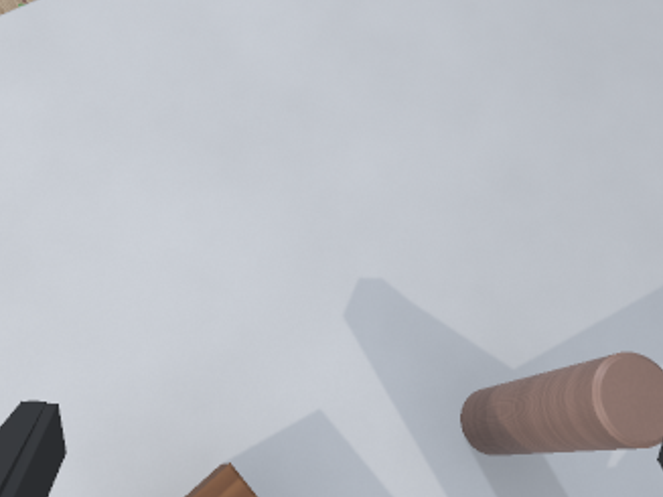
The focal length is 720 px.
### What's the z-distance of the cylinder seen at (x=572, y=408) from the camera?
6.1 inches

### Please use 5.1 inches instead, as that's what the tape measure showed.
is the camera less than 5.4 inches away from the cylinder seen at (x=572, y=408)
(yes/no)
yes

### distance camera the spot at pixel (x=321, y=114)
7.7 inches

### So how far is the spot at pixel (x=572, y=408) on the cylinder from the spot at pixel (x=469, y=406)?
1.9 inches

